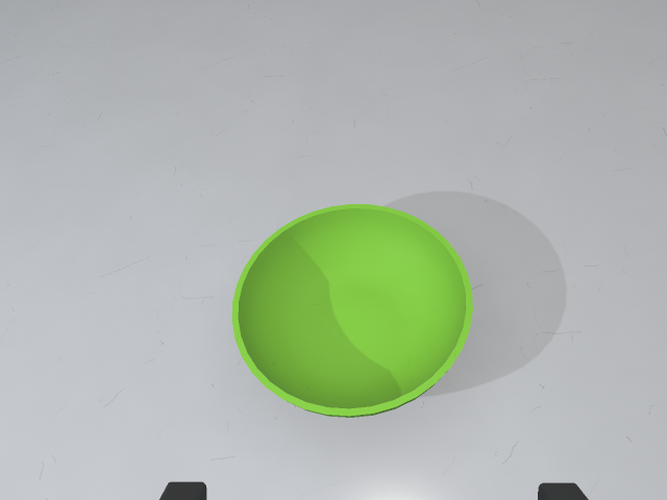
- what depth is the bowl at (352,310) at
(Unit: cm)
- ~28.4 centimeters
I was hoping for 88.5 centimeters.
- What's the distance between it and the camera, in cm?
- ~28.4 centimeters
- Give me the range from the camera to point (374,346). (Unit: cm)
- ~27.1 centimeters
